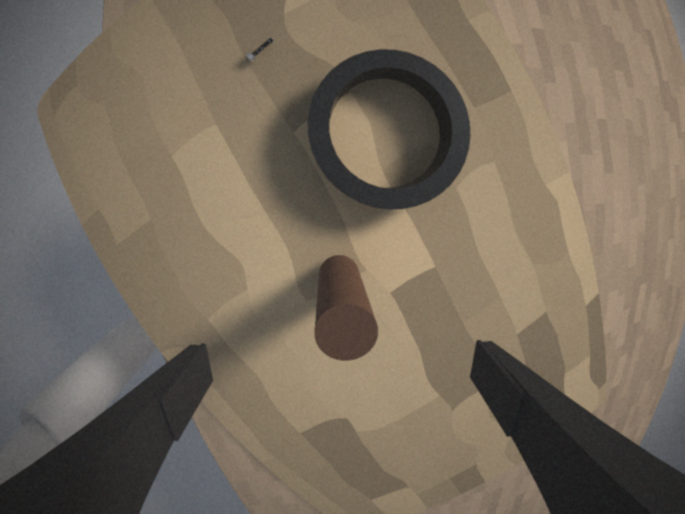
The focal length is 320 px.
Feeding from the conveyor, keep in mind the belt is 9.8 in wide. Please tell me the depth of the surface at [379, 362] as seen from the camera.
Around 9.6 in.
